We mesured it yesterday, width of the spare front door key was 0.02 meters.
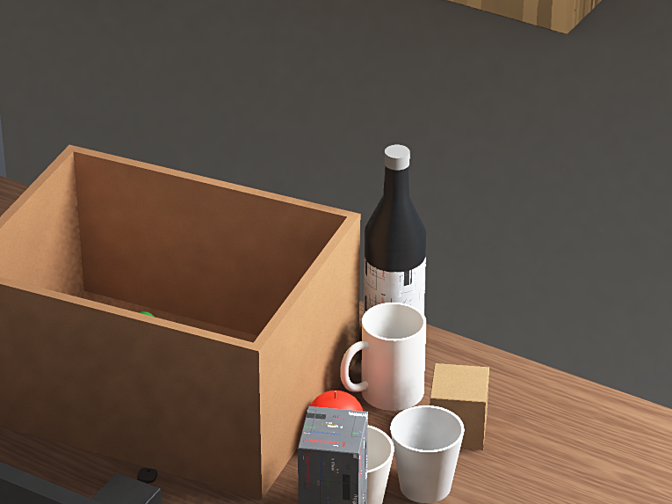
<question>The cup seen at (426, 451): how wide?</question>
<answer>around 0.07 meters</answer>
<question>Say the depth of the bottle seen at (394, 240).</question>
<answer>around 2.87 meters</answer>
